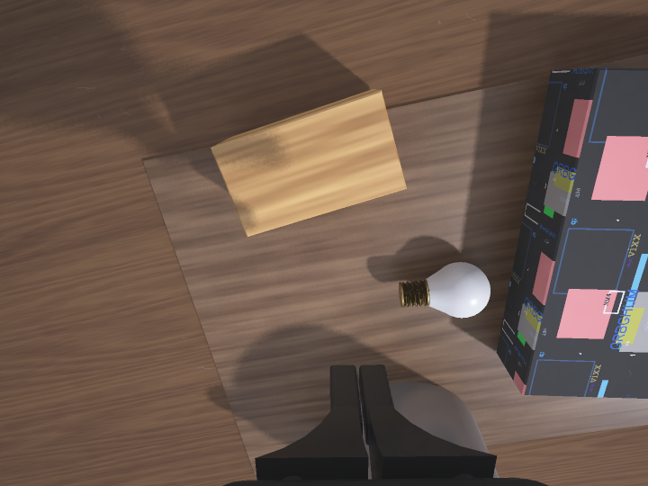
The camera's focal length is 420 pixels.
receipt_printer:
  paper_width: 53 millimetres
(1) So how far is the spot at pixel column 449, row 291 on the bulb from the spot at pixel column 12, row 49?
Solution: Roughly 238 millimetres
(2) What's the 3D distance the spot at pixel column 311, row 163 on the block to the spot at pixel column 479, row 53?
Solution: Roughly 96 millimetres
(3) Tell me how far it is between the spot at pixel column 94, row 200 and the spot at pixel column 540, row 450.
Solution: Roughly 313 millimetres
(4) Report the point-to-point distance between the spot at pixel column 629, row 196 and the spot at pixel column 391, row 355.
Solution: Roughly 144 millimetres
